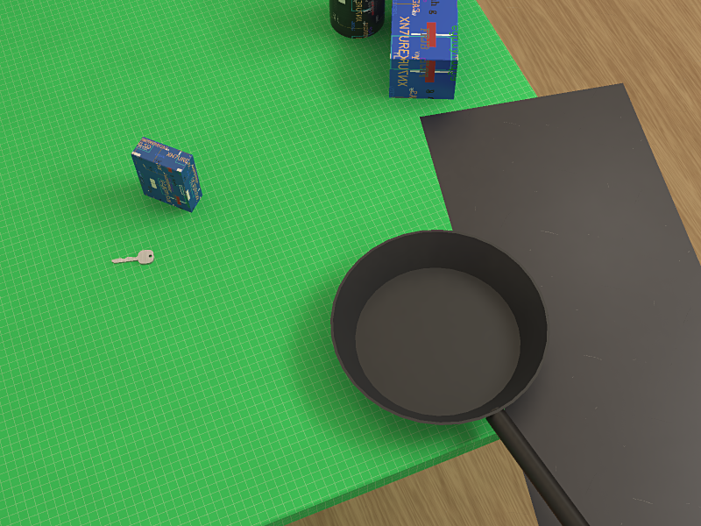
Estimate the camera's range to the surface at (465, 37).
The camera is 1420 mm from the surface at (465, 37).
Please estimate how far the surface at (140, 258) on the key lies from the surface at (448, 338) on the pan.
That's roughly 376 mm.
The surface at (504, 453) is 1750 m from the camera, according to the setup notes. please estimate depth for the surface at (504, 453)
About 1750 mm, going by the photo. Is 1750 m a typo?
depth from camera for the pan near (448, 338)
The camera is 1186 mm from the pan near (448, 338).
